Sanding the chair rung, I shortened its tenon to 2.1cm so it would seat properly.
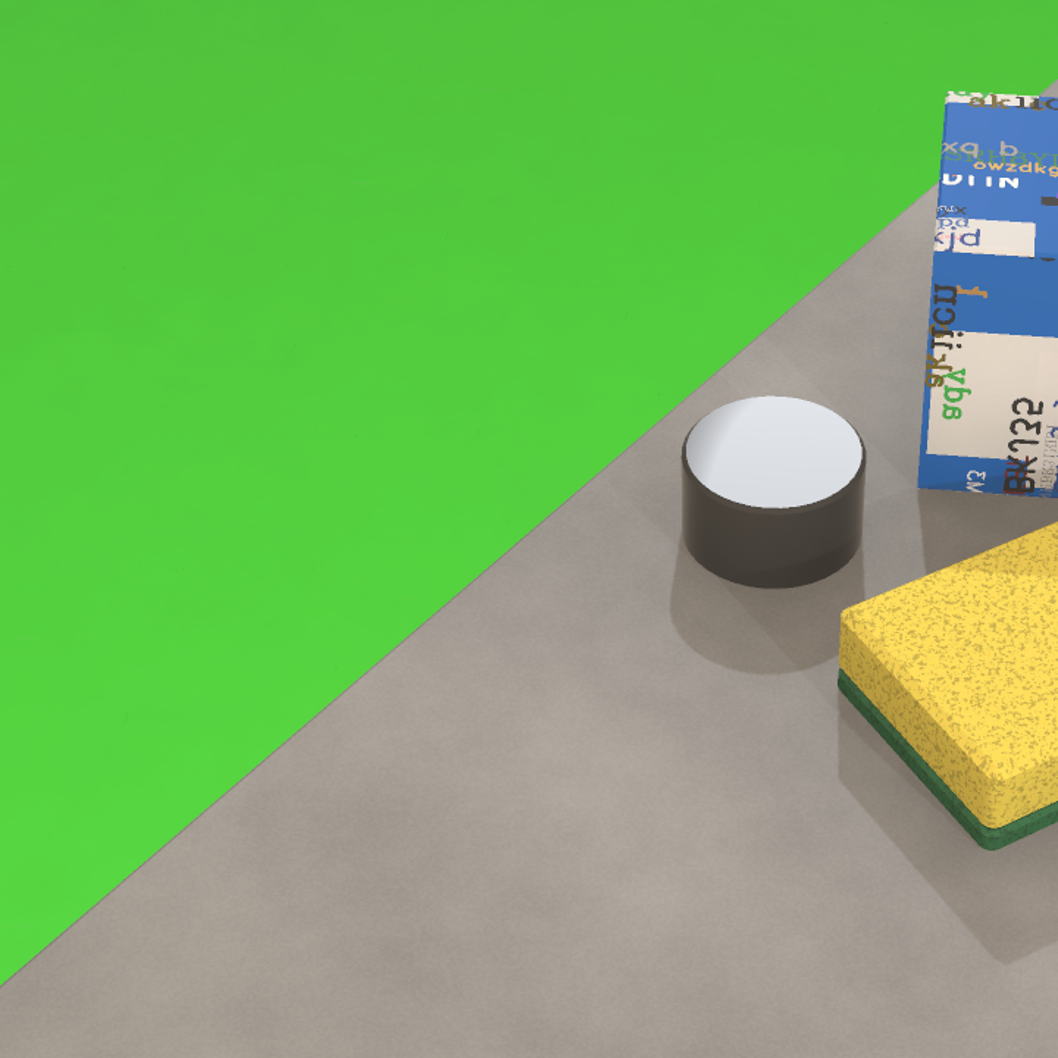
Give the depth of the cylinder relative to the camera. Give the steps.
Real size ≈ 4.2 cm
Edge pixels: (682, 492), (864, 492)
Size in pixels = 864 - 682 = 182 px
Focal length ≈ 2690 px
Depth = focal length × real size / size in pixels = 2690 × 4.2 / 182 = 62.1 cm
